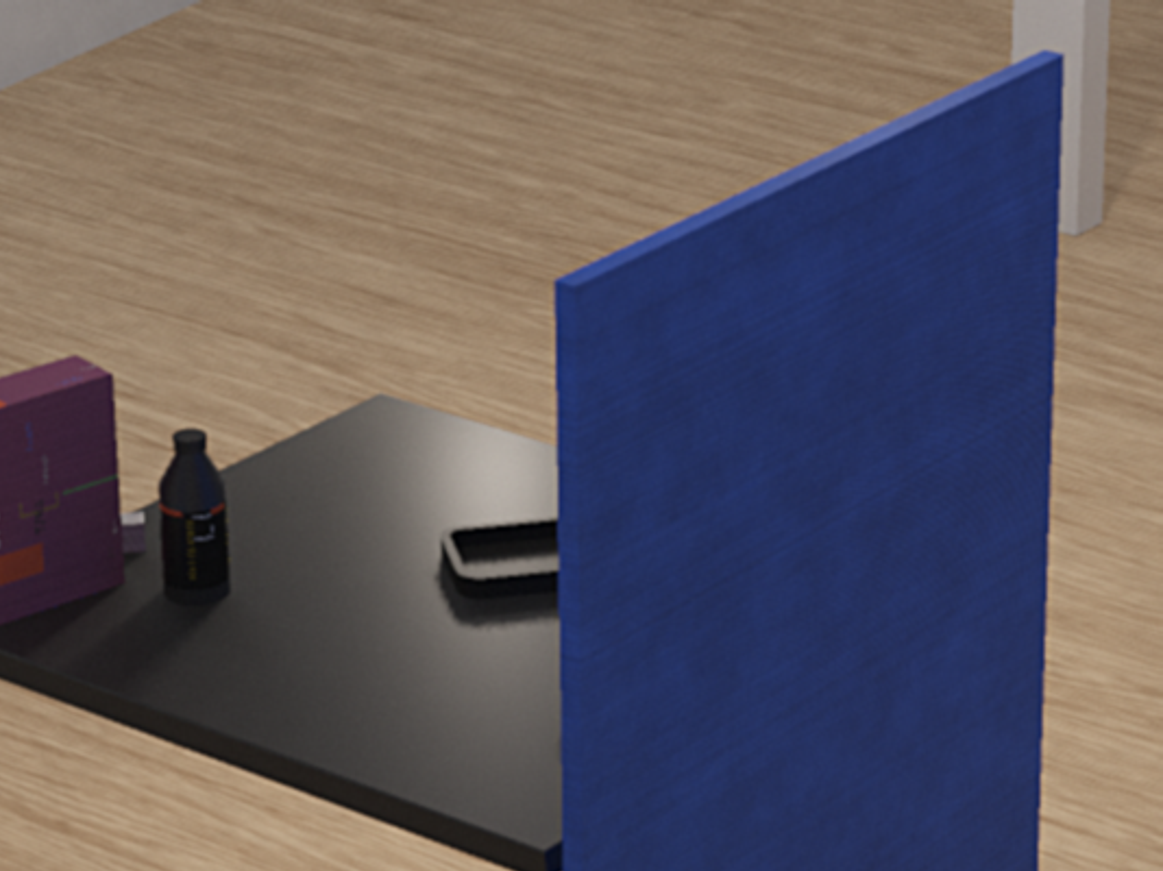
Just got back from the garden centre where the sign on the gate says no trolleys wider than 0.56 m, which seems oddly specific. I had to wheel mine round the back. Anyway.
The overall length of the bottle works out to 0.16 m.
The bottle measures 0.06 m across.
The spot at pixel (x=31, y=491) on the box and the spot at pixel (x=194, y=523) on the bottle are 0.15 m apart.
